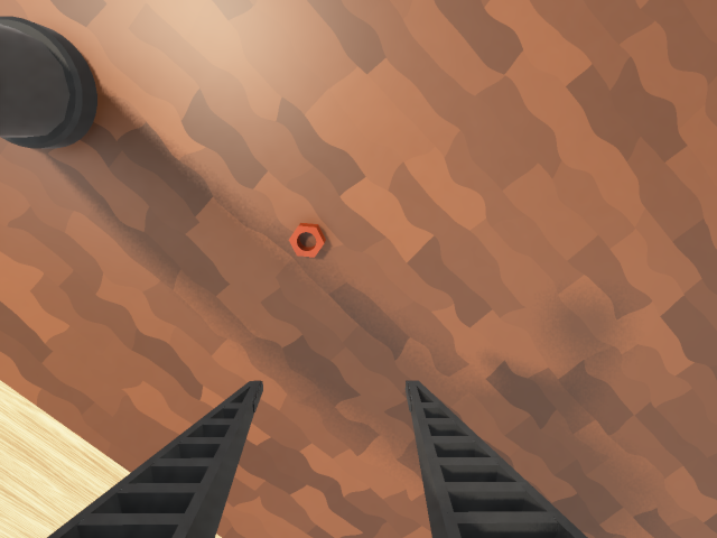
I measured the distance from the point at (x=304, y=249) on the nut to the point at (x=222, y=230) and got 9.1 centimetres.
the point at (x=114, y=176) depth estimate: 40.7 centimetres
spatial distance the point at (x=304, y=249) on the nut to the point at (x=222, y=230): 9.1 centimetres
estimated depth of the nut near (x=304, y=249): 41.4 centimetres
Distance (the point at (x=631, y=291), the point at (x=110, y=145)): 56.8 centimetres
